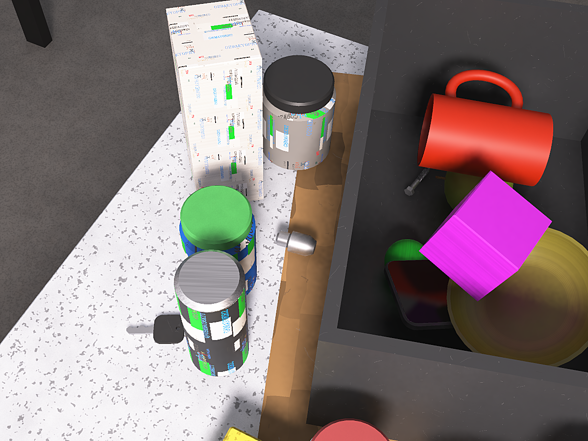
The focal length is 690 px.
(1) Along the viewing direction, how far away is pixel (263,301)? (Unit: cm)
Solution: 64.9
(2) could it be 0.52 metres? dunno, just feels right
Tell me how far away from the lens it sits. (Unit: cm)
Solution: 64.9
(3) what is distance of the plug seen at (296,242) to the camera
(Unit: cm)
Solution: 66.2
